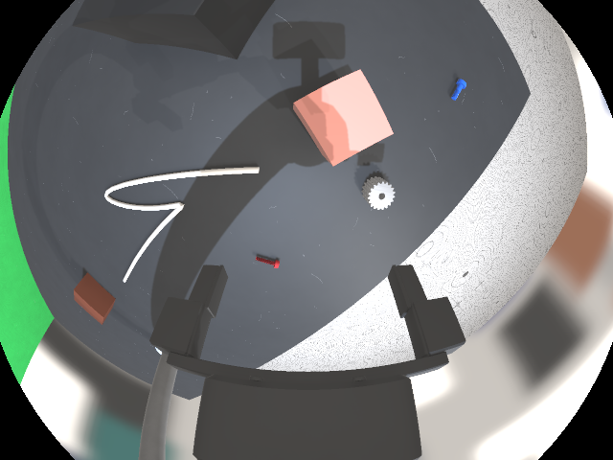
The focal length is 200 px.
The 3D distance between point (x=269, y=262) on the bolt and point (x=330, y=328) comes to 70.8 in.
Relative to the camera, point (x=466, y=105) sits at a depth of 6 in.
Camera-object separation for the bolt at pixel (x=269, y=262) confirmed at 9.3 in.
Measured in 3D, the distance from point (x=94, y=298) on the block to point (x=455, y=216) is 74.9 in.
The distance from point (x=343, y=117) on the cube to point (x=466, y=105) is 7.3 in.
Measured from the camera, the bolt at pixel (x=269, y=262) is 9.3 in away.
